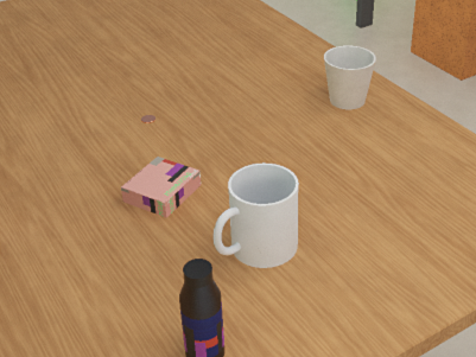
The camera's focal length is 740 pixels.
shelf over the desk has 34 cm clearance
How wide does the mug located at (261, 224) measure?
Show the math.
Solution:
Distance ≈ 90.5 cm
Endpoints: (221, 215), (297, 215)
Apparent size = 297 - 221 = 76 px
Real size = distance * apparent size / focal length = 90.5 * 76 / 740 = 9.3 cm
